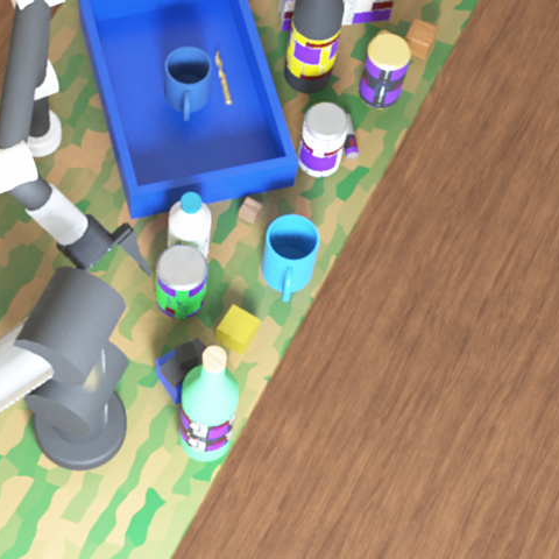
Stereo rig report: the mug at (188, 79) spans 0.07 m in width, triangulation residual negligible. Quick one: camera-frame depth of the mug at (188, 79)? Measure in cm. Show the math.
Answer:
Physical size = 7.0 cm (your figure)
Edge pixels: (164, 82), (208, 85)
Size in pixels = sqrt((208 - 164)**2 + (85 - 82)**2) = 44 px
Focal length ~ 1610 px
Depth = focal length * physical size / size in pixels = 1610 * 7.0 / 44 = 256.1 cm
